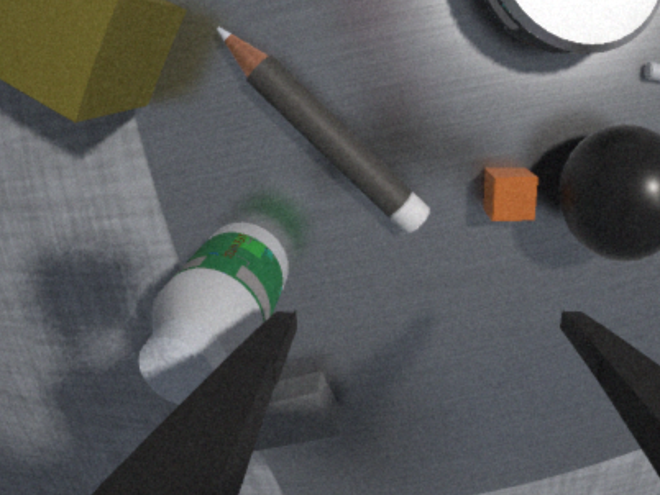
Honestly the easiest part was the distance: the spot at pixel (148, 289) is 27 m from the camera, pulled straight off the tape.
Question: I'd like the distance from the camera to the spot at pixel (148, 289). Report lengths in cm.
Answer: That 27 m doesn't fit this picture. I'd estimate 27.2 centimeters.

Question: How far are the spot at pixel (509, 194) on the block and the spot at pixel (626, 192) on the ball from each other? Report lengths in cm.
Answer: about 5.5 centimeters

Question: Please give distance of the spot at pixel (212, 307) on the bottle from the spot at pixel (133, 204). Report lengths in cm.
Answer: about 10.9 centimeters

